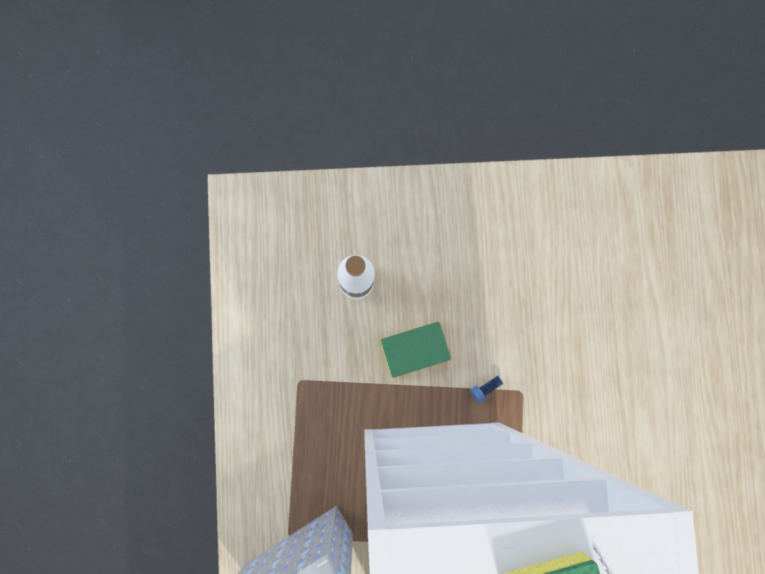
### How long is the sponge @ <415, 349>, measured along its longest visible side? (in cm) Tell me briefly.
around 11.1 cm

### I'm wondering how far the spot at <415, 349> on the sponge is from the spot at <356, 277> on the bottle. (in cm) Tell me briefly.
About 23.4 cm.

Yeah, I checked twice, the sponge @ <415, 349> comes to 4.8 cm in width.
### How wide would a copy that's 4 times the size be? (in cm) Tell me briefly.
It works out to 19.2 cm.

